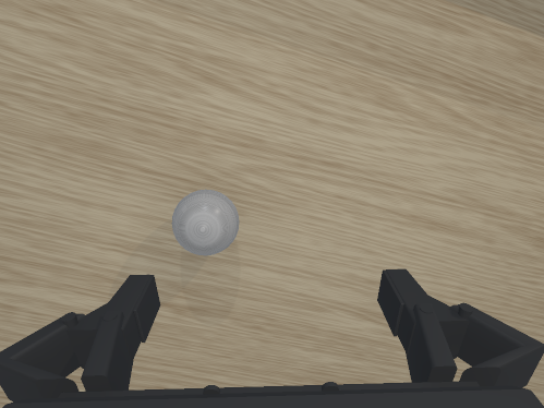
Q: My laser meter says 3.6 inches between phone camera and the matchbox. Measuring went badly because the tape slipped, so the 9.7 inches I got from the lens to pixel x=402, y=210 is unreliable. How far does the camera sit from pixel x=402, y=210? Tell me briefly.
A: Estimated at 8.8 inches.
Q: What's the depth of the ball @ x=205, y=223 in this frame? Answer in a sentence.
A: The ball @ x=205, y=223 sits about 6.7 inches away.
